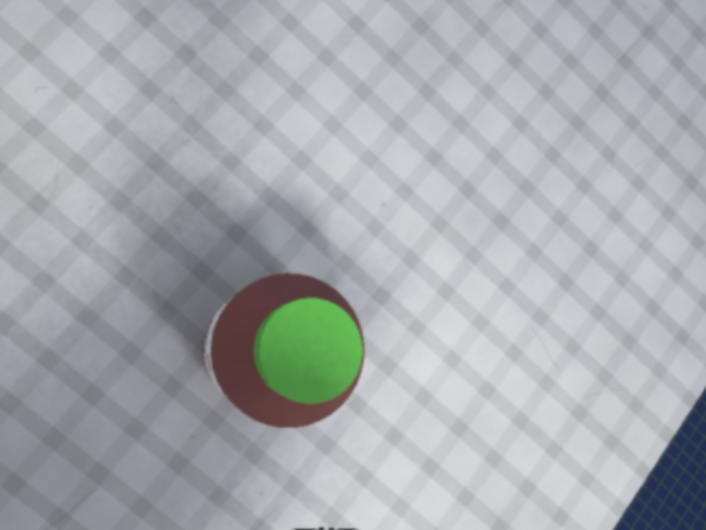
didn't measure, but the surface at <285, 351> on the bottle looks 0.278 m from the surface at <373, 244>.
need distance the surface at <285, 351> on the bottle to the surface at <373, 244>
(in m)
0.138 m
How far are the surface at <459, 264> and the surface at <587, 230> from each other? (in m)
0.076 m
